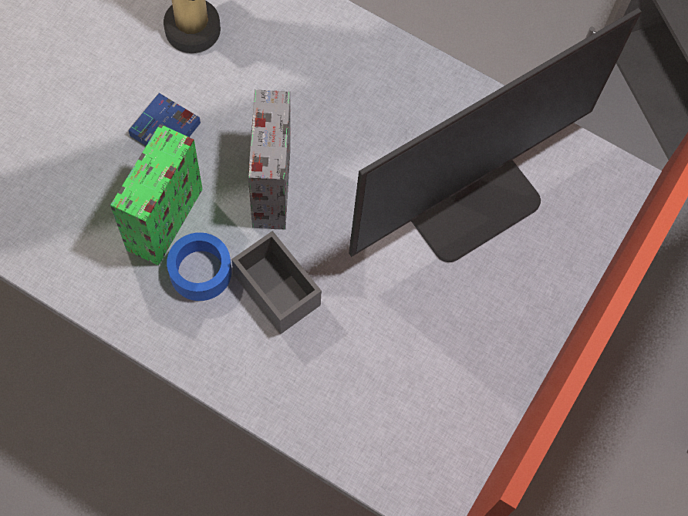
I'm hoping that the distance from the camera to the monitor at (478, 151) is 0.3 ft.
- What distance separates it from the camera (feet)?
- approximately 6 ft
